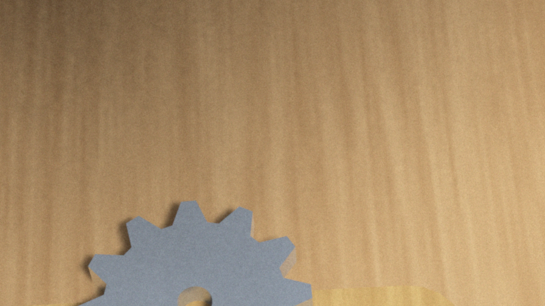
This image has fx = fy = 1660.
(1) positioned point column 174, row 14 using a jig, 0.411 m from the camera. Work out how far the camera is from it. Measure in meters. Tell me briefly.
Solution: From what you told me, 0.411 m.
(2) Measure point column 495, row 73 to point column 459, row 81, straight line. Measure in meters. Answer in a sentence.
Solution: I get 0.009 m.
